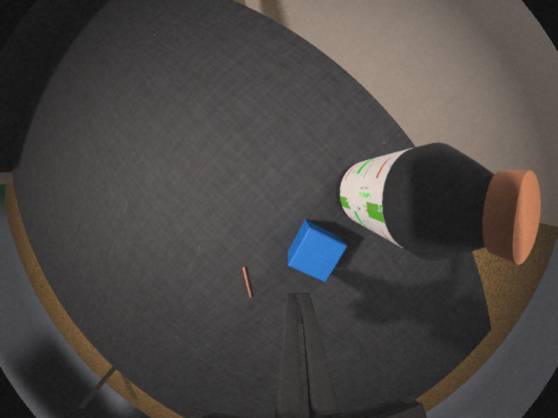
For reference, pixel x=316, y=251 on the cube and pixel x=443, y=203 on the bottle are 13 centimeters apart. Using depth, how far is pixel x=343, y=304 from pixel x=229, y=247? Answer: ~17 centimeters
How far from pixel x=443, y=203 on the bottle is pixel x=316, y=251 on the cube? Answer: 13 centimeters
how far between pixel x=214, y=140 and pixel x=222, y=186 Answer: ~6 centimeters
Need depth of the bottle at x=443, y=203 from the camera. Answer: ~7 centimeters
